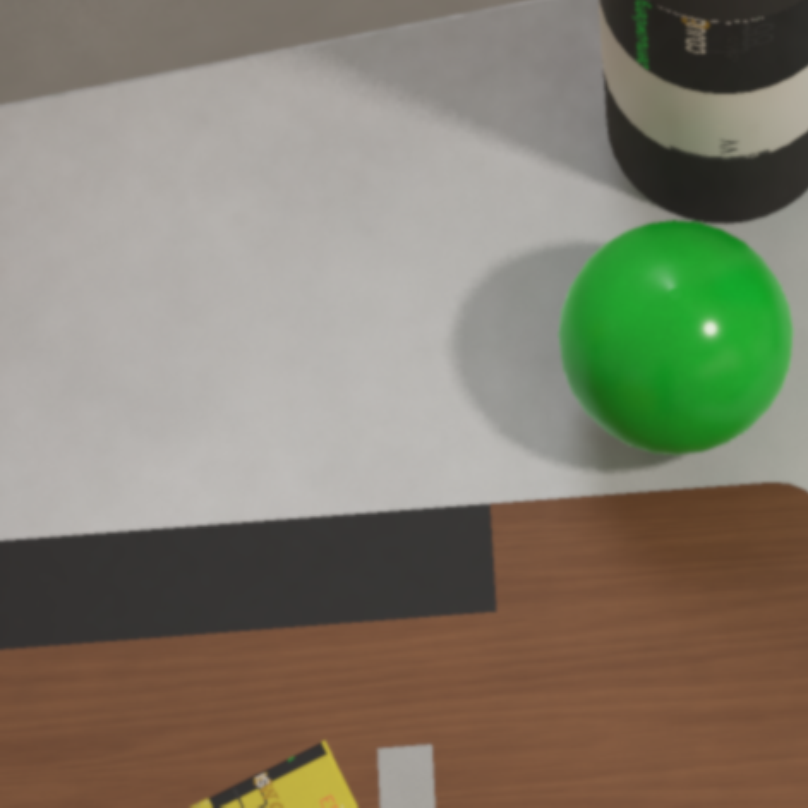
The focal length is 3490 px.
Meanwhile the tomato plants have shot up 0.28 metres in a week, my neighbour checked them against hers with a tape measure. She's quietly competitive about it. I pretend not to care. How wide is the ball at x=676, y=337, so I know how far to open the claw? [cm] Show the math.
Distance from the camera ≈ 83.0 cm
Opposite edges: (594, 418), (758, 254)
Size in the image = √((758 − 594)² + (418 − 254)²) = 232 px
Real size = distance from the camera × size in the image / focal length = 83.0 × 232 / 3490 = 5.5 cm
